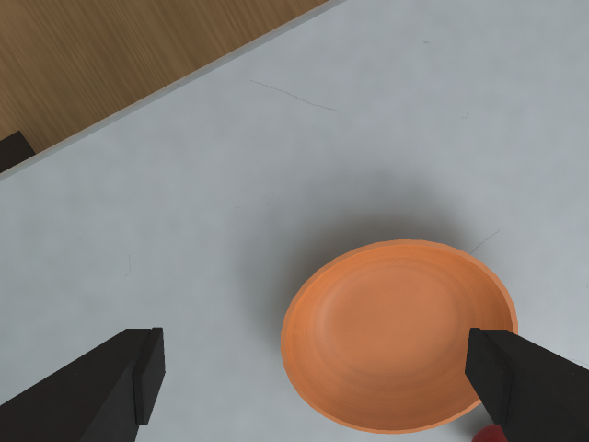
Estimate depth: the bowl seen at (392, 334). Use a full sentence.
Measured from the camera, the bowl seen at (392, 334) is 334 millimeters away.
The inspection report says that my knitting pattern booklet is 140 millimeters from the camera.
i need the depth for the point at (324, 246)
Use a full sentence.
The distance from the camera to the point at (324, 246) is 315 millimeters.
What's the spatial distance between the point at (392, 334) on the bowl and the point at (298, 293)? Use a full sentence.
The direct distance between the point at (392, 334) on the bowl and the point at (298, 293) works out to 73 millimeters.
